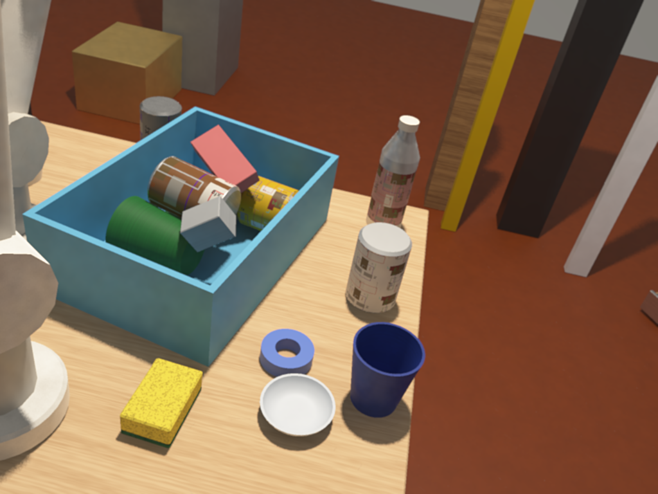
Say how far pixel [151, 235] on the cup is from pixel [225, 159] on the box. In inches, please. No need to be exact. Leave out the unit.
7

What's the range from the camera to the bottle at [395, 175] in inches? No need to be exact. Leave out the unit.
39

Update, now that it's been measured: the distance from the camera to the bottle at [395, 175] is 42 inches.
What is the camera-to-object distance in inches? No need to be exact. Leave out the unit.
42

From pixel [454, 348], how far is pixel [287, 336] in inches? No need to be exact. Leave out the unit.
54

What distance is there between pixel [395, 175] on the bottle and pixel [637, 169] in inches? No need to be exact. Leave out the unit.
63

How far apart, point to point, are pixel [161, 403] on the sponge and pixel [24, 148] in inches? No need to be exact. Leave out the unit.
16

